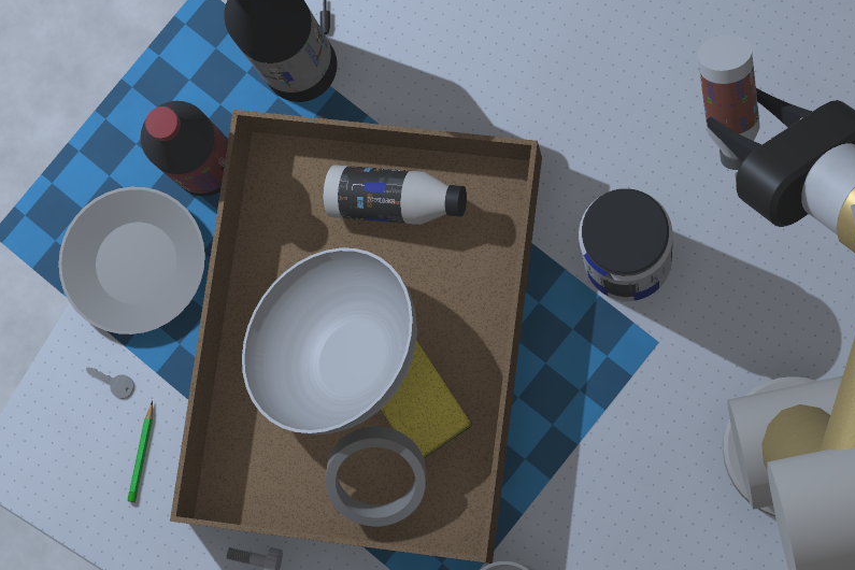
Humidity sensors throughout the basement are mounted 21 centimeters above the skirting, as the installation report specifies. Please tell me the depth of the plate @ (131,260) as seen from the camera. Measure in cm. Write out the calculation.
Real span ≈ 14.8 cm
Endpoints: (78, 313), (184, 207)
Span in pixels = √((184 - 78)² + (313 - 207)²) = 150 px
Focal length ≈ 1950 px
Depth = focal length × real span / span in pixels = 1950 × 14.8 / 150 = 192.4 cm
